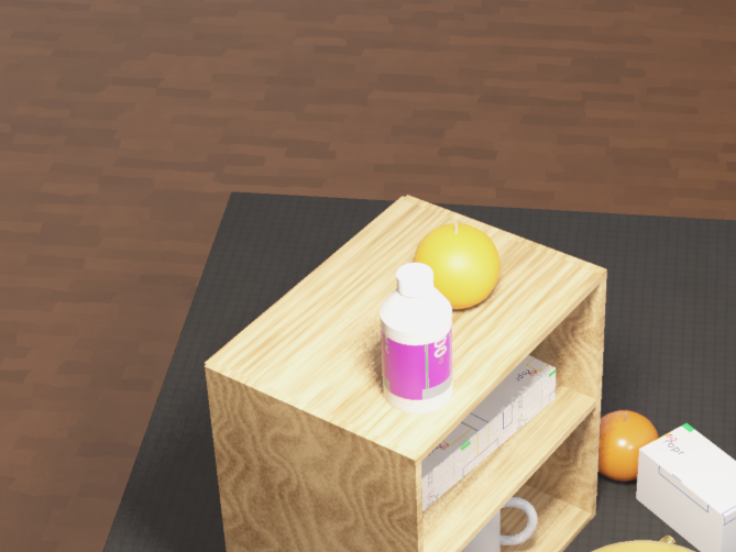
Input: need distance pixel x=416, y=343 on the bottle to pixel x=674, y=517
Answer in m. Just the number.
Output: 0.5
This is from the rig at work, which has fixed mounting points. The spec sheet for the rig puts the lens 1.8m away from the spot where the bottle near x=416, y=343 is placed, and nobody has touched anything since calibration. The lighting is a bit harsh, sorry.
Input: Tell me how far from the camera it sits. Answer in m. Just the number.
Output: 1.8
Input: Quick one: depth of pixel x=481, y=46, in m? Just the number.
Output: 5.1
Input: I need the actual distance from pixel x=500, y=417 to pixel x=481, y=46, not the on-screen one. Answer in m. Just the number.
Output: 3.1
